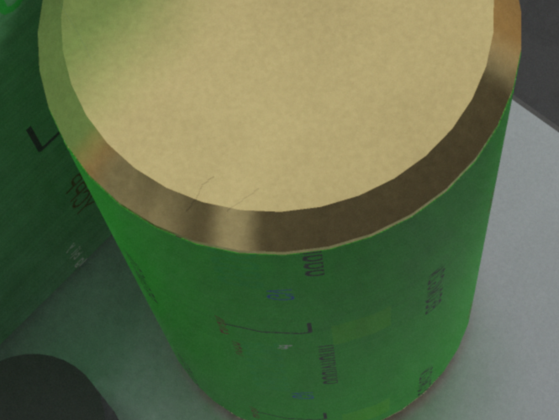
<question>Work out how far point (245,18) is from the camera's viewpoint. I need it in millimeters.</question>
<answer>Around 192 mm.</answer>
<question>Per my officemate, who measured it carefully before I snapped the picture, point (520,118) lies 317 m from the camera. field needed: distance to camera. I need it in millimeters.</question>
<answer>317 m can't be right. It looks like about 317 mm.</answer>
